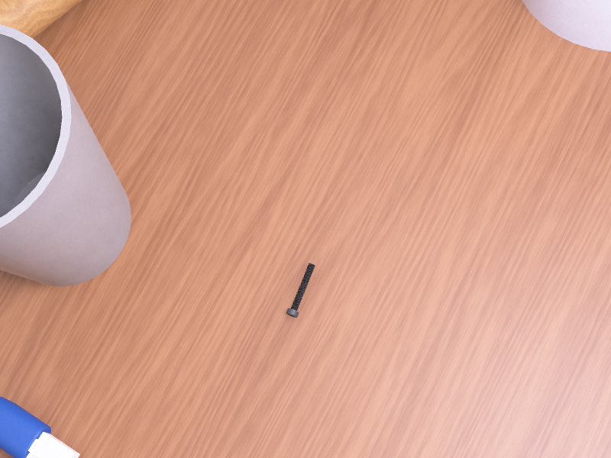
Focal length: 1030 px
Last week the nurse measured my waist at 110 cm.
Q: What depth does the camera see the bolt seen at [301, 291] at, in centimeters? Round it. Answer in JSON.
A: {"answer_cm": 40}
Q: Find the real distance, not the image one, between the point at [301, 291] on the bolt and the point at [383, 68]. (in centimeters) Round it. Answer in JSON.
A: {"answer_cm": 10}
